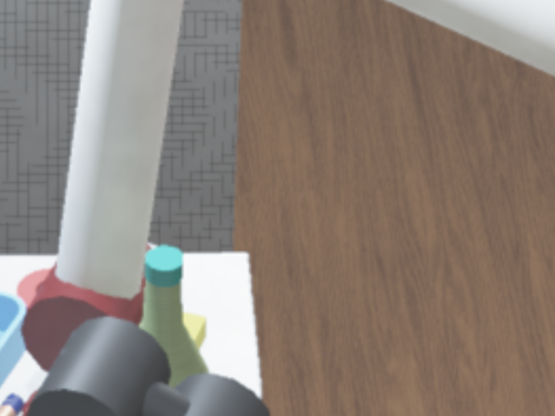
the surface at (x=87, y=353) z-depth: 2.59 m
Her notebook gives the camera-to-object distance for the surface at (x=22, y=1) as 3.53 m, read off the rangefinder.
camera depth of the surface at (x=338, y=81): 5.16 m
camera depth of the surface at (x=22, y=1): 3.53 m
